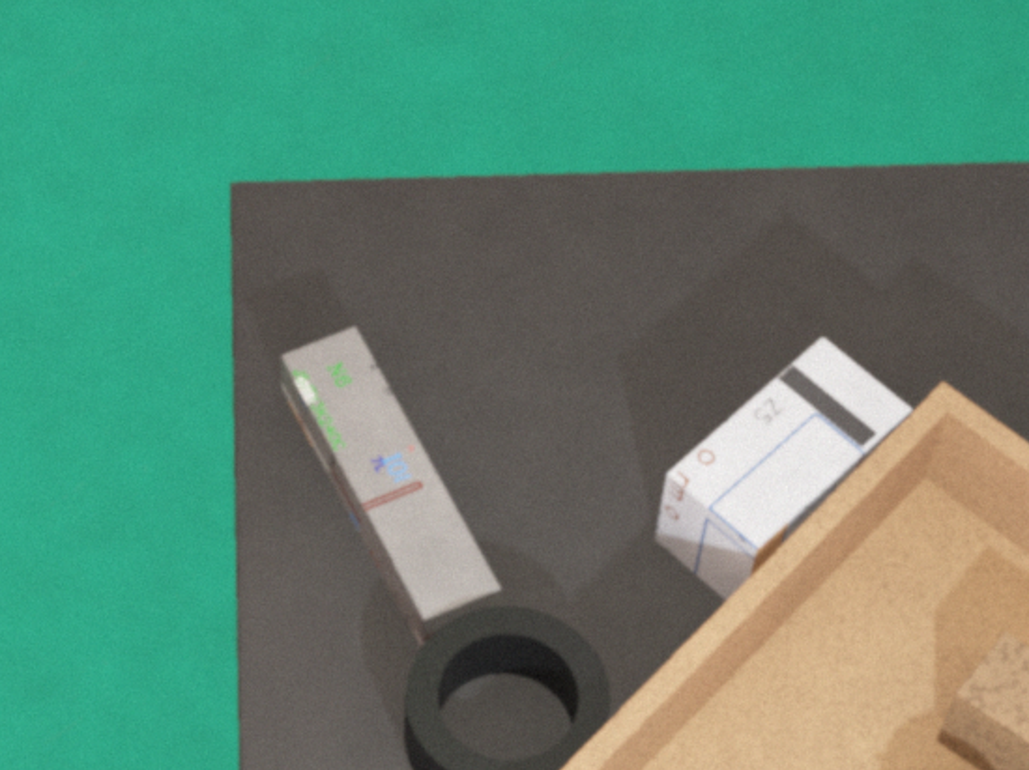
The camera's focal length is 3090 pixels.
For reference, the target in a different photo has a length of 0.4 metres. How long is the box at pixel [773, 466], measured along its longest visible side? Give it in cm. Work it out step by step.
Depth ~ 172.2 cm
Endpoints: (677, 558), (862, 370)
Size in pixels = sqrt((862 - 677)**2 + (558 - 370)**2) = 264 px
Real size = depth * size in pixels / focal length = 172.2 * 264 / 3090 = 14.7 cm
